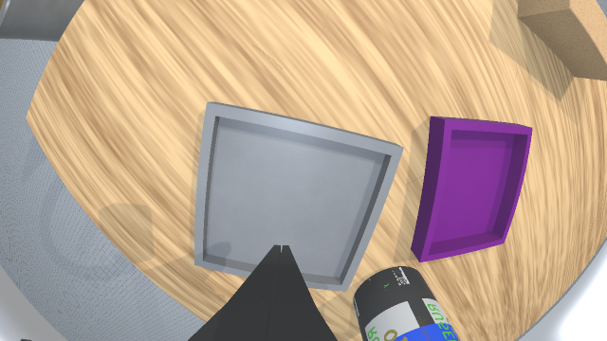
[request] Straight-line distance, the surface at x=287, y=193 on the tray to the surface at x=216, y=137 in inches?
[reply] roughly 2 in
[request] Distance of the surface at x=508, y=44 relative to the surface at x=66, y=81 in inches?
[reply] roughly 14 in
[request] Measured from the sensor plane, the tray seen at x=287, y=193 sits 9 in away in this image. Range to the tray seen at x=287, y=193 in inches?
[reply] 9 in
